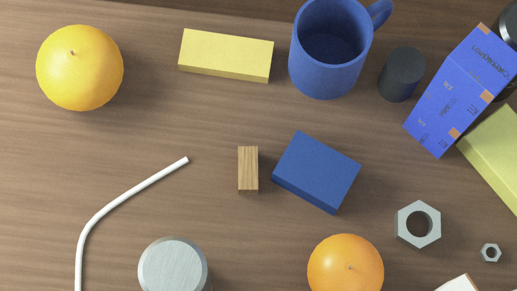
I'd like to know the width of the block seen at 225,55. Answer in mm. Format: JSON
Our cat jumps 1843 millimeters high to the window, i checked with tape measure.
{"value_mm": 40}
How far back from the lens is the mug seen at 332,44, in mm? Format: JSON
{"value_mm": 861}
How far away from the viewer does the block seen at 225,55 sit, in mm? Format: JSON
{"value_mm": 841}
